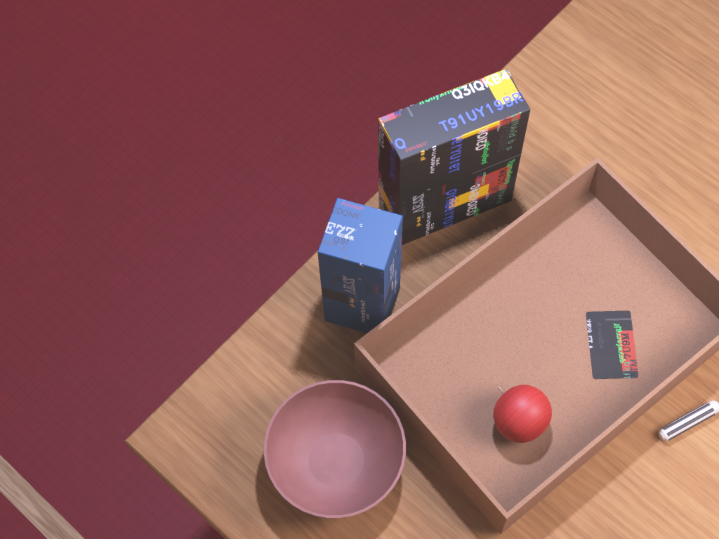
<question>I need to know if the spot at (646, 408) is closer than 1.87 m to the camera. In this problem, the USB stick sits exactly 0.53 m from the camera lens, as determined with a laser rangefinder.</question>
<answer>yes</answer>
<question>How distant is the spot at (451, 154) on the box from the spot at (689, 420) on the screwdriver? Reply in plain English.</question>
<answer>roughly 0.41 m</answer>
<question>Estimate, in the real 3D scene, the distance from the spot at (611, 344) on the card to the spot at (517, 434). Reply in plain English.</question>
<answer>Somewhere around 0.18 m.</answer>
